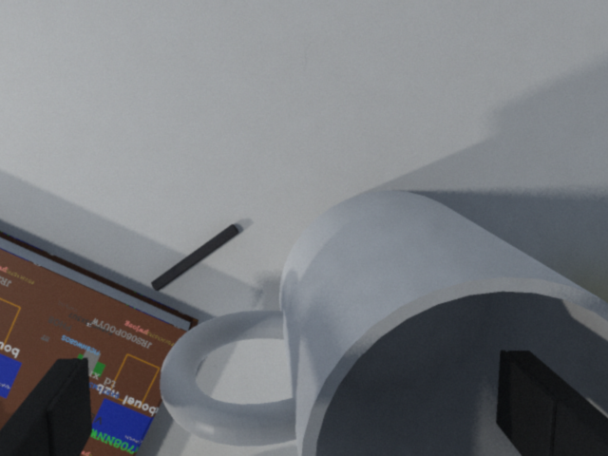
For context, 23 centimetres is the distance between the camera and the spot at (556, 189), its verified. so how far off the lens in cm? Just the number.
23
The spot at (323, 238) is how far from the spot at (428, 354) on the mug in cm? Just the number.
7
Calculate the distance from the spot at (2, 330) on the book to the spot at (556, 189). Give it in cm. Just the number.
19.6
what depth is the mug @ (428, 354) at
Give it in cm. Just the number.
23.5
